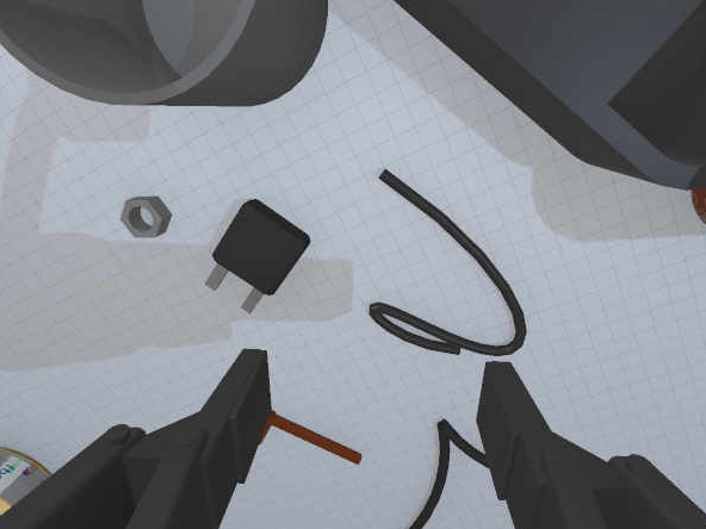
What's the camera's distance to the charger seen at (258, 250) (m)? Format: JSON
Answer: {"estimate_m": 0.196}
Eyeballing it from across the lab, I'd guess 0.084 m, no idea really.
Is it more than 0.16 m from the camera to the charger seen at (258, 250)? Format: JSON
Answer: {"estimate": true}
